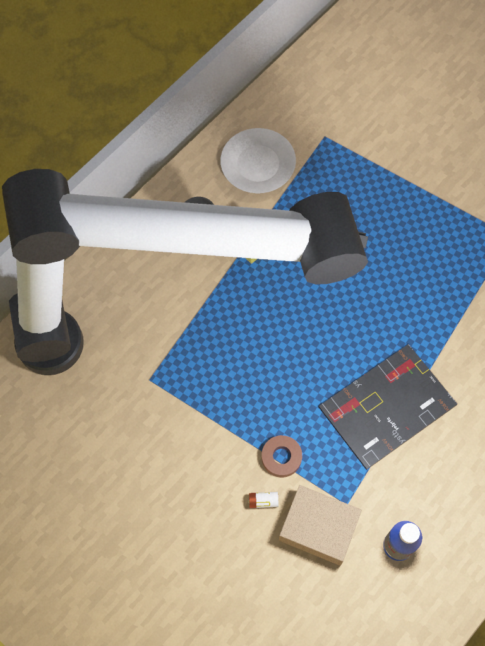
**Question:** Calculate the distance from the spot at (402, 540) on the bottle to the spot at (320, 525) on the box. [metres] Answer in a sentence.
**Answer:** Between the spot at (402, 540) on the bottle and the spot at (320, 525) on the box, the distance is 0.14 metres.

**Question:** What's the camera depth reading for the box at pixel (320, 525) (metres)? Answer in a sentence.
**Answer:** The z-distance from the camera to the box at pixel (320, 525) is 1.58 metres.

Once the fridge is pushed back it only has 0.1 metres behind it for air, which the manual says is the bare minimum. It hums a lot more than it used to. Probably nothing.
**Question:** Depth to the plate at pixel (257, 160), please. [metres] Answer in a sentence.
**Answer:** The distance from the camera to the plate at pixel (257, 160) is 1.9 metres.

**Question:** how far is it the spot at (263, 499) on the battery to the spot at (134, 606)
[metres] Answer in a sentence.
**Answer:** From the spot at (263, 499) on the battery to the spot at (134, 606) it is 0.28 metres.

